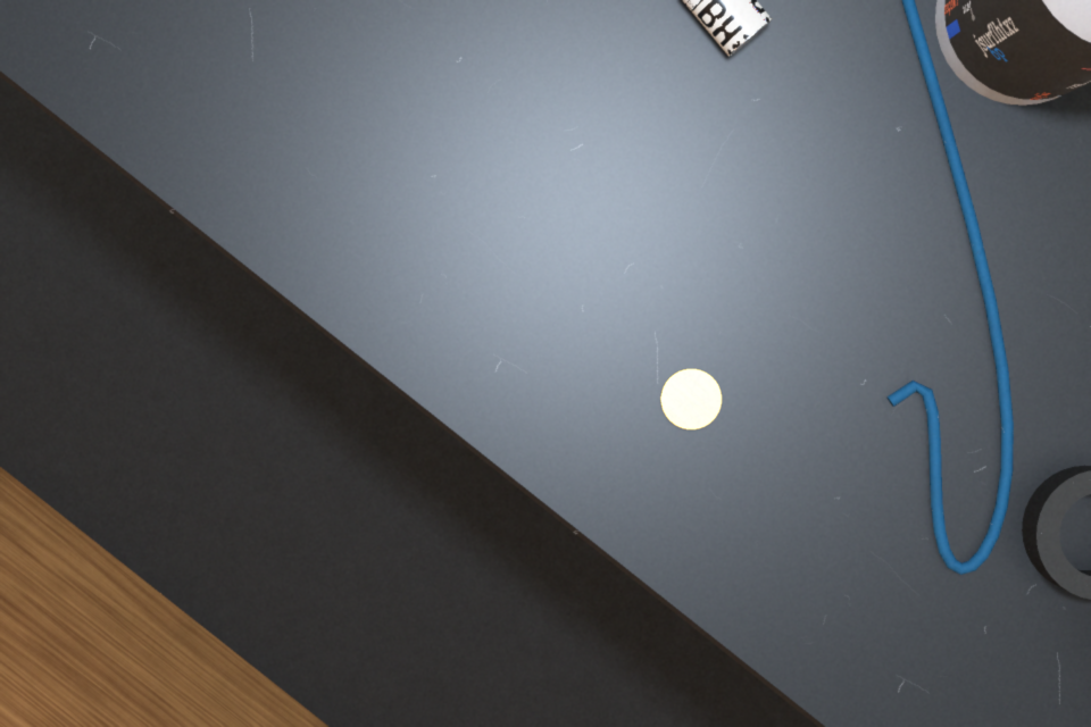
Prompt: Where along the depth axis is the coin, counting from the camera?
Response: 64 cm

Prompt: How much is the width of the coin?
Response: 2.3 cm

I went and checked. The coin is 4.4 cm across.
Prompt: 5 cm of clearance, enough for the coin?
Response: Yep

